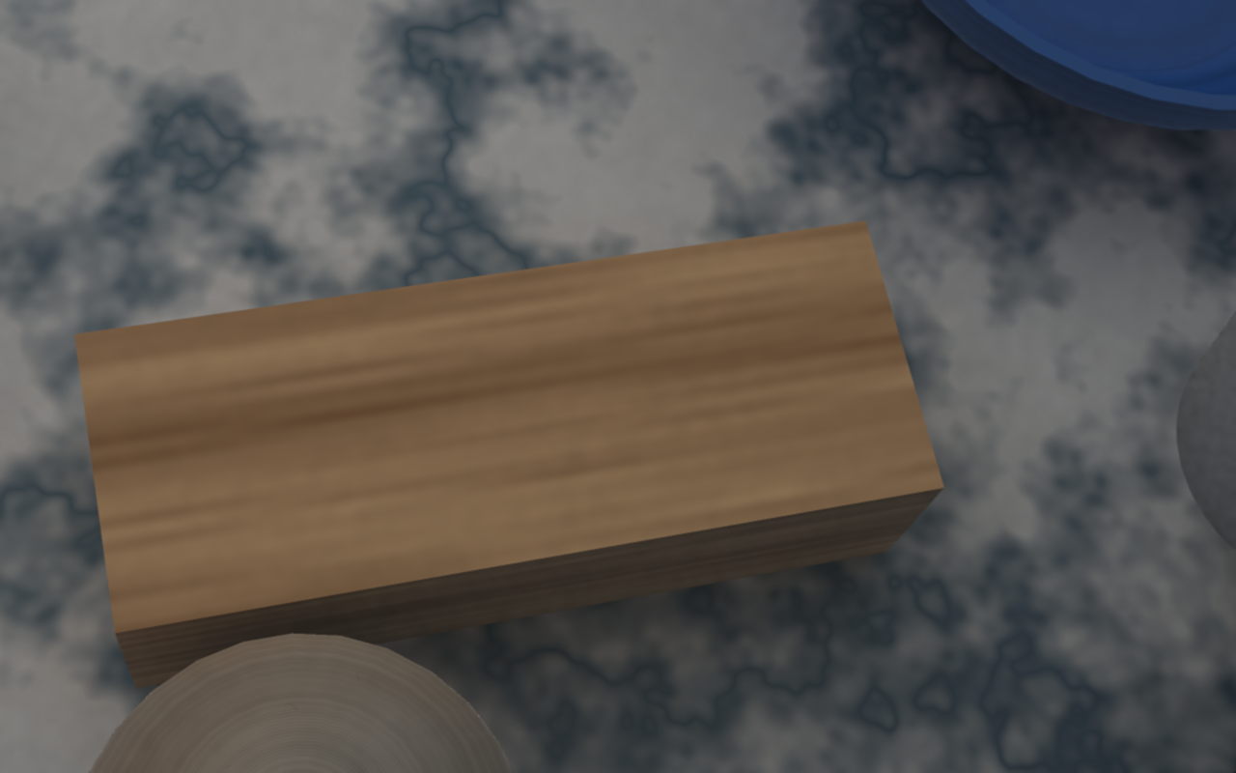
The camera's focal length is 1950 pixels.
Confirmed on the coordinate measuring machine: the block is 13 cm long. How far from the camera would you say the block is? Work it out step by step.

Real size ≈ 13.0 cm (from the question)
Edge pixels: (99, 511), (915, 394)
Apparent size = √((915 − 99)² + (511 − 394)²) = 824 px
Depth = focal length × real size / apparent size = 1950 × 13.0 / 824 = 30.8 cm
